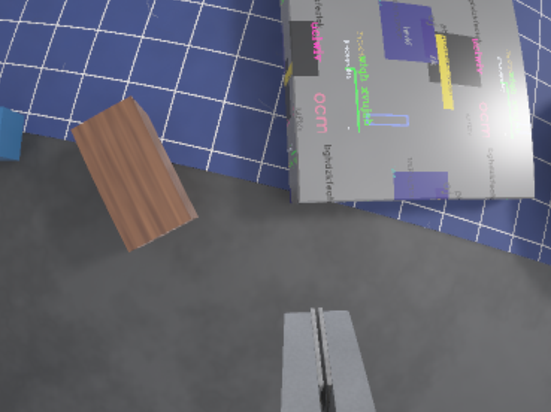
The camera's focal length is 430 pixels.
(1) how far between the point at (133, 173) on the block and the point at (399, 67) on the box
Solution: 13.4 centimetres
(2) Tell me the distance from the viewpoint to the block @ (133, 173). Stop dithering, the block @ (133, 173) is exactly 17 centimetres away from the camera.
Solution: 17 centimetres
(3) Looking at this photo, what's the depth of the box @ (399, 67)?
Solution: 19.6 centimetres
